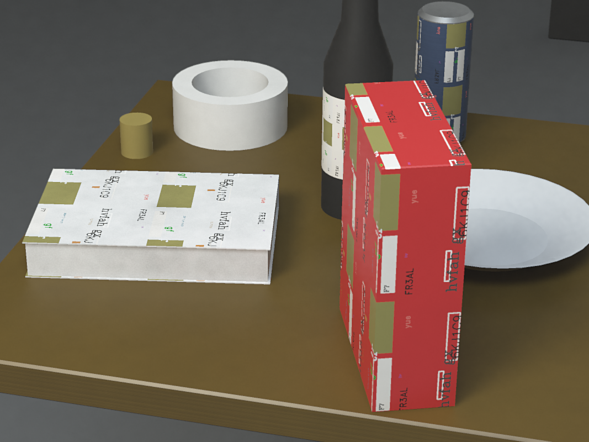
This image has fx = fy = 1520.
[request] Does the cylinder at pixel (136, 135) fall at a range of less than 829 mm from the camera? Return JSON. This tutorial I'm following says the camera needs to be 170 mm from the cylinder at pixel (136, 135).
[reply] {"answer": false}
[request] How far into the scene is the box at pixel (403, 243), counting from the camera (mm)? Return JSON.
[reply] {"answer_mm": 1021}
